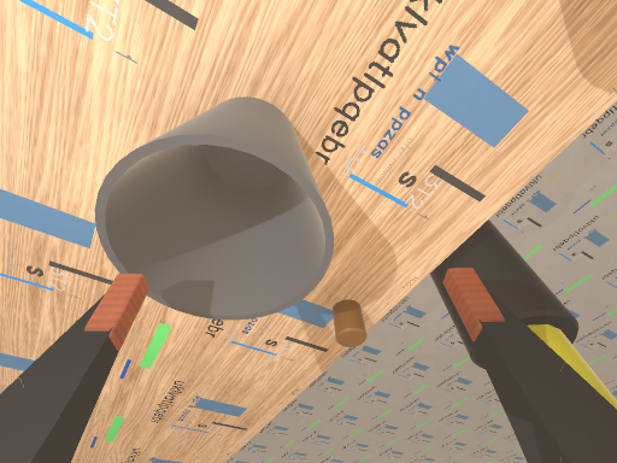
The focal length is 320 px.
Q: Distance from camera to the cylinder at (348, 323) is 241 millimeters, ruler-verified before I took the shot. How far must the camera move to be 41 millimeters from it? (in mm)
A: That comes to 200 millimeters.
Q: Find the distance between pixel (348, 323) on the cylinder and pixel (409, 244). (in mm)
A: I get 75 millimeters.
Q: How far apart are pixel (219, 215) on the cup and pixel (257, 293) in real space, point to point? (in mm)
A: It comes to 54 millimeters.
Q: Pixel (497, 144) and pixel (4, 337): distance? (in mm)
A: It comes to 412 millimeters.
